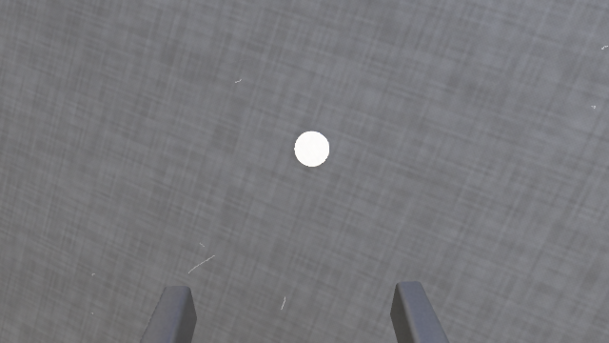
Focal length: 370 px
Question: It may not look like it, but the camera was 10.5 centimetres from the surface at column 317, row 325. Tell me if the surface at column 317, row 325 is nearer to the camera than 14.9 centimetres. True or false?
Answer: True.

